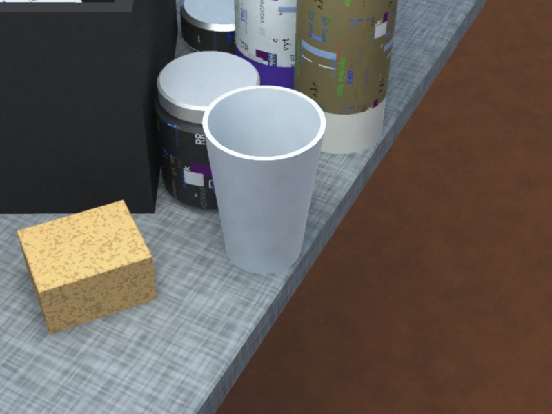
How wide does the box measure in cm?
7.5 centimetres
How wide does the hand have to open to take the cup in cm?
6.8 centimetres
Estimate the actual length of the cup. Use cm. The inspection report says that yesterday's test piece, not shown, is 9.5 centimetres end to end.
12.8 centimetres
